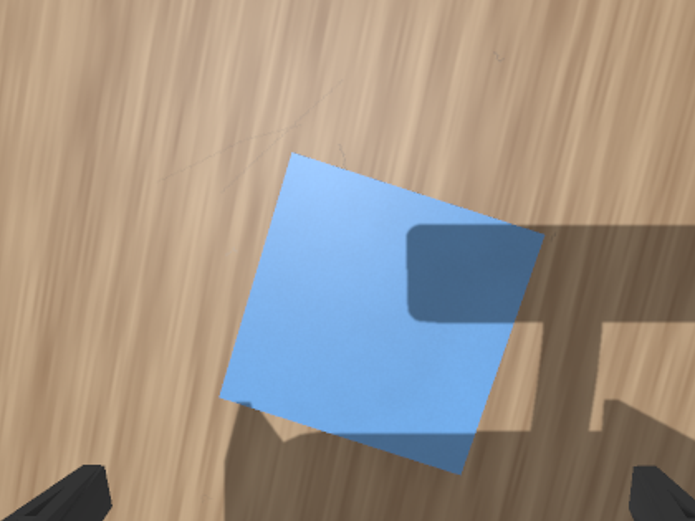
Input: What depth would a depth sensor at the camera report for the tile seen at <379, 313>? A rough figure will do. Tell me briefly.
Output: I'd estimate 7 inches.
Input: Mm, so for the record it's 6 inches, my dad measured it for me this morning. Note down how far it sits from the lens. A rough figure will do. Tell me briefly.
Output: The answer is 6 inches.
